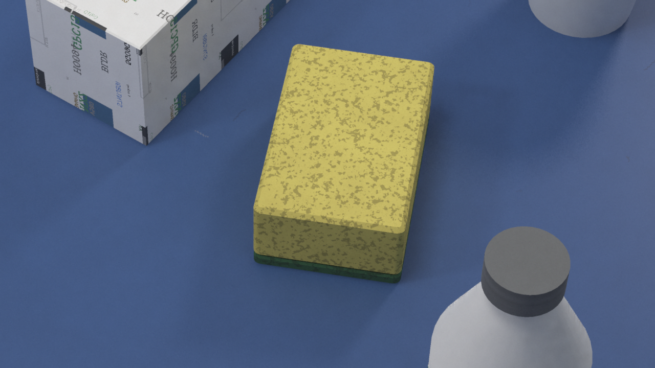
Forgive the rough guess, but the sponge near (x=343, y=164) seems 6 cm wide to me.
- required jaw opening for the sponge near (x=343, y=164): 7 cm
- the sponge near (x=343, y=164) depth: 90 cm
